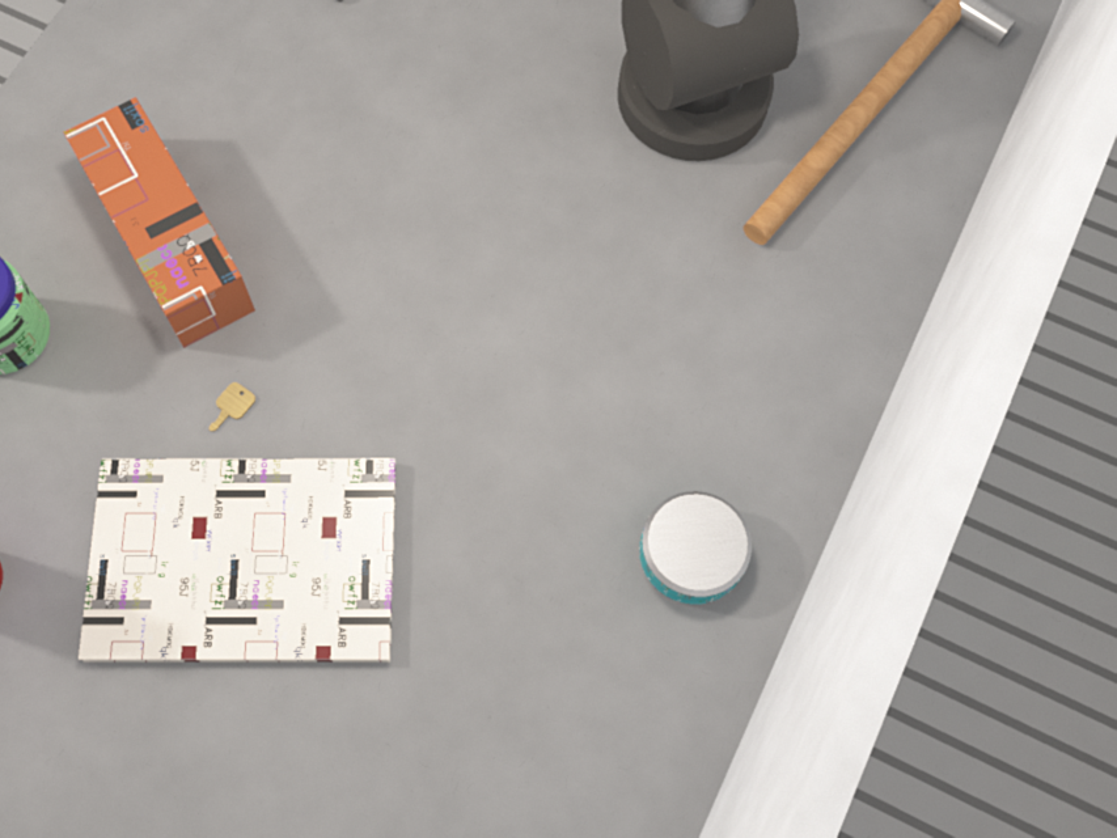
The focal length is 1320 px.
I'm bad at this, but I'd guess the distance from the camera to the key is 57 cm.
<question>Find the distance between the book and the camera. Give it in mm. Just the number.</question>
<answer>1043</answer>
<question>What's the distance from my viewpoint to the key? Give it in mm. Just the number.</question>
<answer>1102</answer>
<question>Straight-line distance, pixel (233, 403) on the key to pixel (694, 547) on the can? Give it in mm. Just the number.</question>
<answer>399</answer>
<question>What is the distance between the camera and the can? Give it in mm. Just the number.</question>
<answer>1020</answer>
